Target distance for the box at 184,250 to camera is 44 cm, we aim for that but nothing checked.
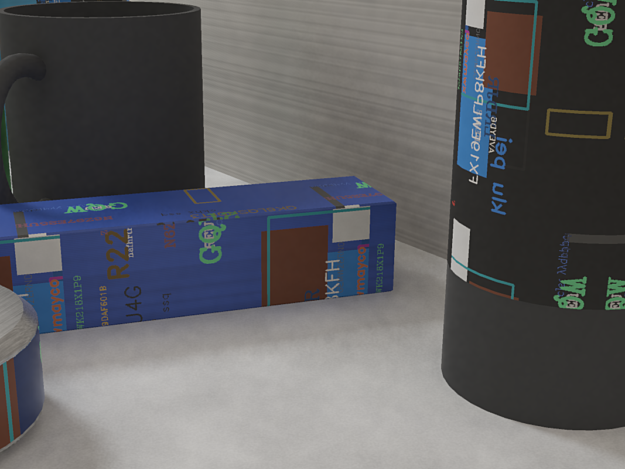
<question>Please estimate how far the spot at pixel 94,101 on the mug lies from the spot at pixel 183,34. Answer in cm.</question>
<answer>5 cm.</answer>
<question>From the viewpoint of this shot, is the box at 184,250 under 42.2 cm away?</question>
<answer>Yes.</answer>
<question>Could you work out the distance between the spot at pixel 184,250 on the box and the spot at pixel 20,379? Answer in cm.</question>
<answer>10.5 cm.</answer>
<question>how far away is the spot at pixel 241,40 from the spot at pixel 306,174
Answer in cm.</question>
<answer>9.2 cm.</answer>
